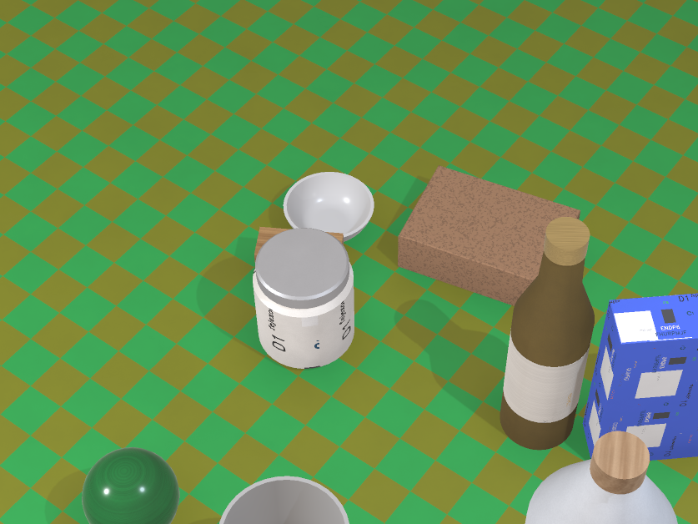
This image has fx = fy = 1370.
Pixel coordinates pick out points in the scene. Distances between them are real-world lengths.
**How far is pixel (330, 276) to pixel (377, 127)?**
about 11.2 in

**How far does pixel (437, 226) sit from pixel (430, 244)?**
about 0.8 in

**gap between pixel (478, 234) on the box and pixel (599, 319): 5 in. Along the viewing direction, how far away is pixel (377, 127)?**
about 52.3 in

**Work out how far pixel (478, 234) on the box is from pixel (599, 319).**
5 in

